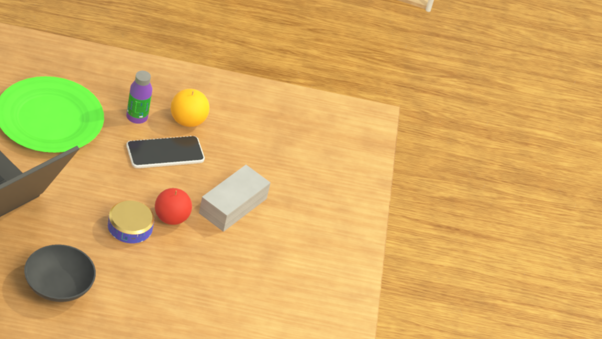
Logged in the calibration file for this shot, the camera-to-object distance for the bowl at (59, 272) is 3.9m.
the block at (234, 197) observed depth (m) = 4.1
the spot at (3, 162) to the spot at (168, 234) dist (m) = 0.4
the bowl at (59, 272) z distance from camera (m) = 3.9
